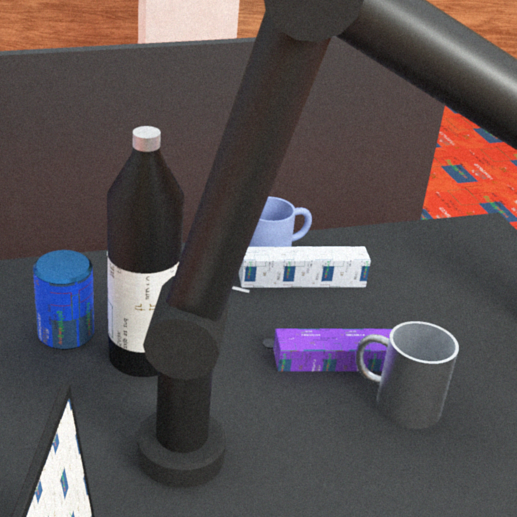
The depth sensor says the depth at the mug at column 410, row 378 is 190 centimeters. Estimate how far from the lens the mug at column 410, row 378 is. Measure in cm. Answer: 190 centimeters
